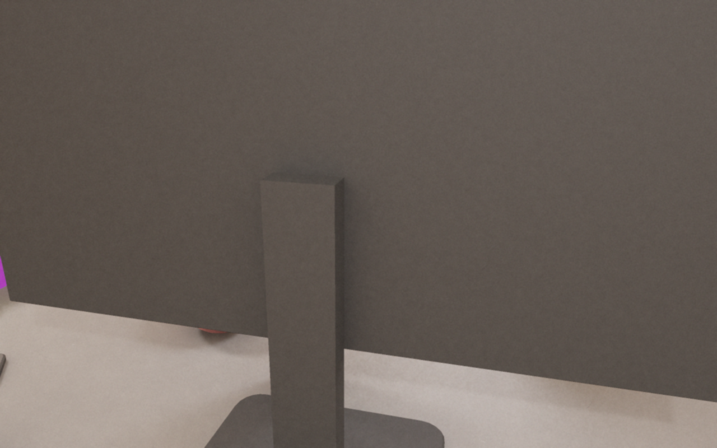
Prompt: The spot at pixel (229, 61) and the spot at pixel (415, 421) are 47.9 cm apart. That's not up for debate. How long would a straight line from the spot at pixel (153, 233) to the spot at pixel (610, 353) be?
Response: 45.8 cm

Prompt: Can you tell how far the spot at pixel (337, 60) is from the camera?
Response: 46.3 cm

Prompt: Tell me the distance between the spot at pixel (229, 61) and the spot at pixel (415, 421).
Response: 47.9 cm

